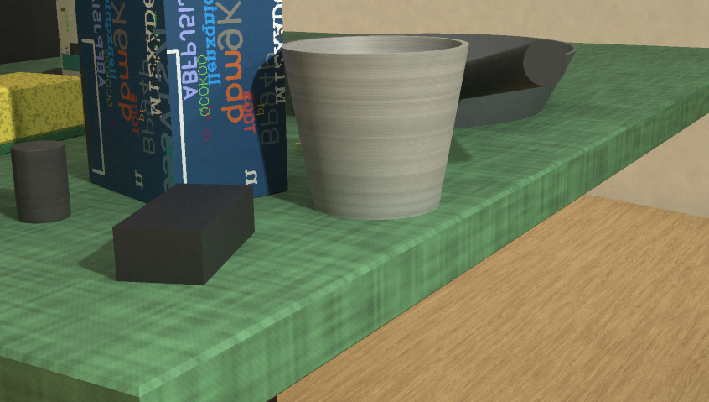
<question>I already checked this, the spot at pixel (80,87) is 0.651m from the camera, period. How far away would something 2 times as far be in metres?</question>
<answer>Going by the figure you gave, it's 1.302m.</answer>
